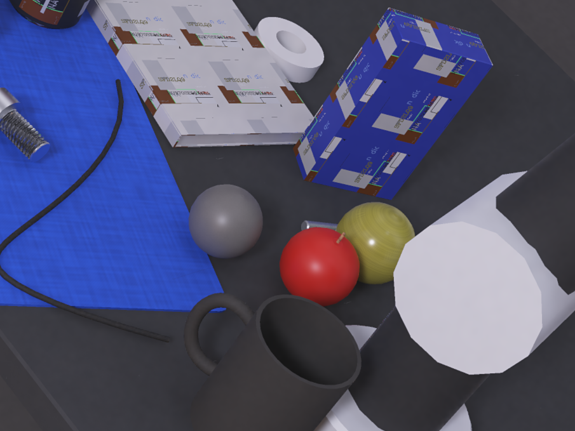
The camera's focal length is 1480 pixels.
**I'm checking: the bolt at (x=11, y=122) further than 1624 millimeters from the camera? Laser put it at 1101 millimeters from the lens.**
No.

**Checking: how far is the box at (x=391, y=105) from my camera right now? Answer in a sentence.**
It's 1235 millimeters away.

